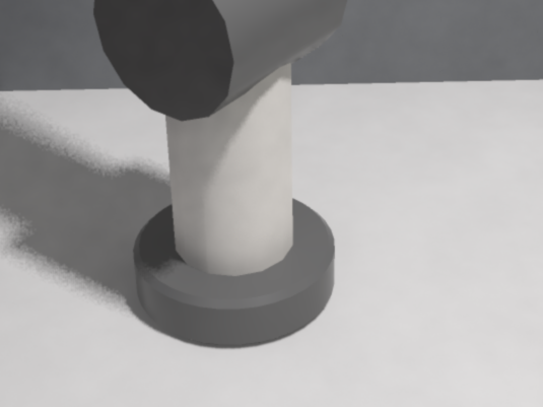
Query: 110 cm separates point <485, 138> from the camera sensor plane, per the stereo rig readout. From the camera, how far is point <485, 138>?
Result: Using the given value, 110 cm.
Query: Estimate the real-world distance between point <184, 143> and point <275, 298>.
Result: 13.4 cm
